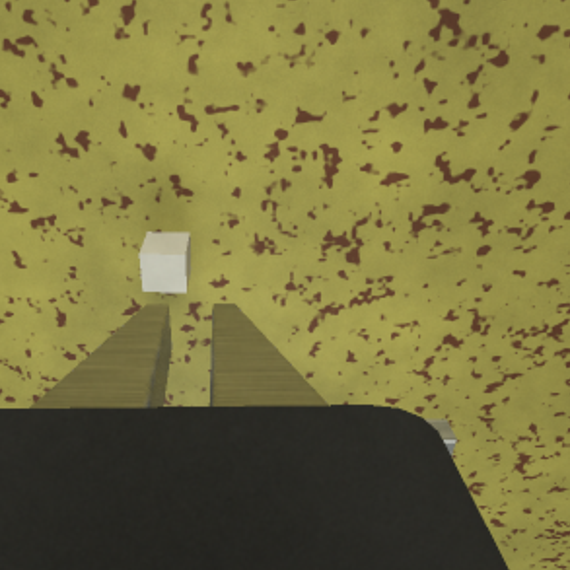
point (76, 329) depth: 236 mm.
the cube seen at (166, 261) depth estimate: 194 mm.
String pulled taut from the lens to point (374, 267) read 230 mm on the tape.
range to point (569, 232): 227 mm.
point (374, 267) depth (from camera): 230 mm.
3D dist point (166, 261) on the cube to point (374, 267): 99 mm.
